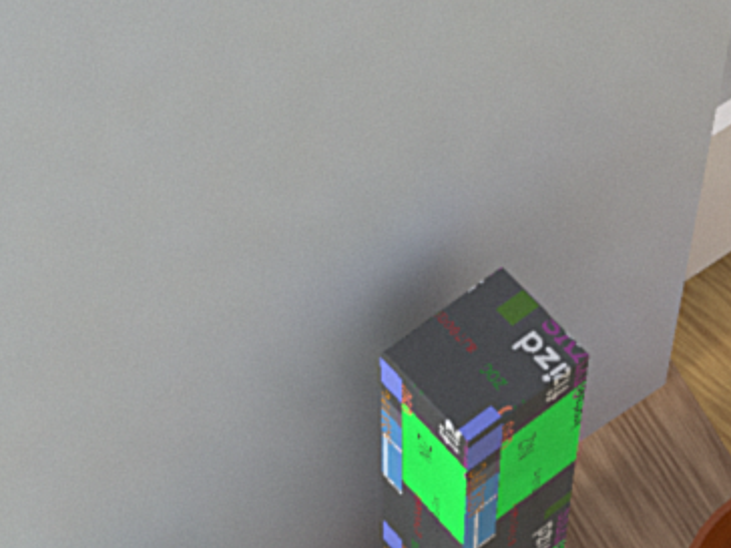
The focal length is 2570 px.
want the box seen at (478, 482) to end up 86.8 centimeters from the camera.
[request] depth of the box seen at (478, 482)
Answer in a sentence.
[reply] The camera is separated from the box seen at (478, 482) by 74.9 centimeters.
